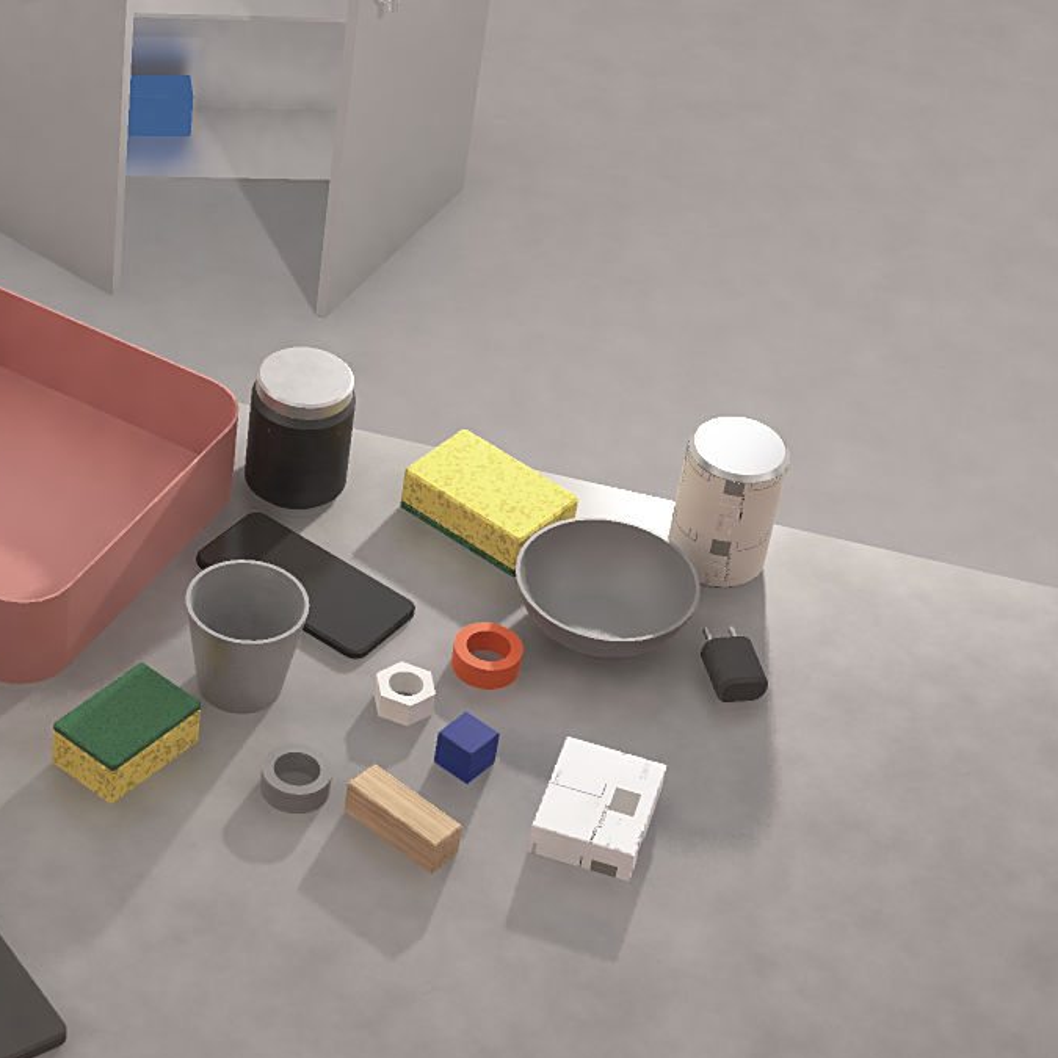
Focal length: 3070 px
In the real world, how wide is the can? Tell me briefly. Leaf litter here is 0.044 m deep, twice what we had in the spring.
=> Width-wise, the can comes in at 0.07 m.
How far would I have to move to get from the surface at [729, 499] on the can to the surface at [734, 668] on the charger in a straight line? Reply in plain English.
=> Straight-line distance, the surface at [729, 499] on the can to the surface at [734, 668] on the charger: 0.13 m.
